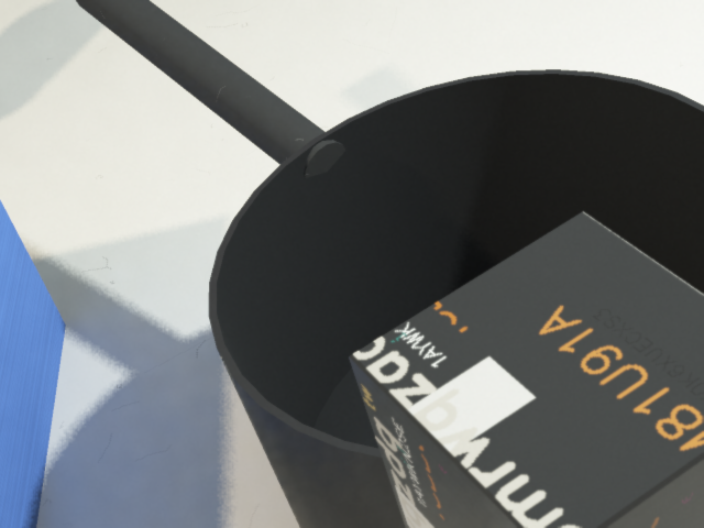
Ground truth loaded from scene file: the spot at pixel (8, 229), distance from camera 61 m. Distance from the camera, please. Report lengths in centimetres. About 60.9 centimeters, going by the photo. Is 61 m a typo?
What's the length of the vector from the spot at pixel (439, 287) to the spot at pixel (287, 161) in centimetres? 11.2 centimeters
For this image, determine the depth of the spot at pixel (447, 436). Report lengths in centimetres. 26.6 centimeters
